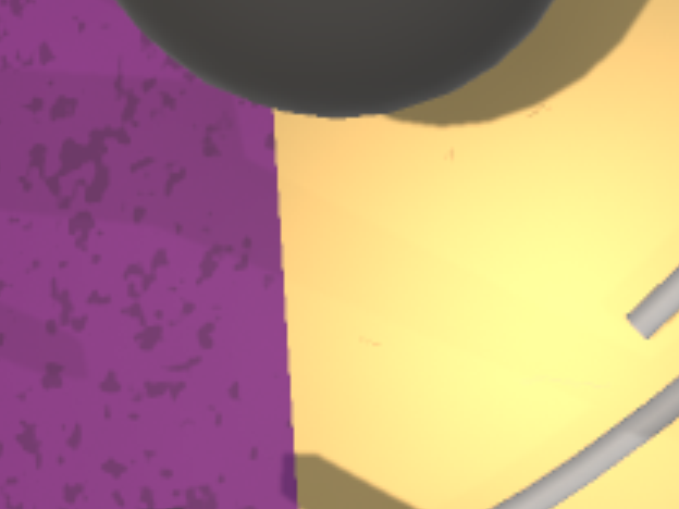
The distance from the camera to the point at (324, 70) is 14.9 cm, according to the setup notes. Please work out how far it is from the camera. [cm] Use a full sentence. The point at (324, 70) has a depth from the camera of 14.9 cm.
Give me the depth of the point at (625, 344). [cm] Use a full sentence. The depth of the point at (625, 344) is 19 cm.
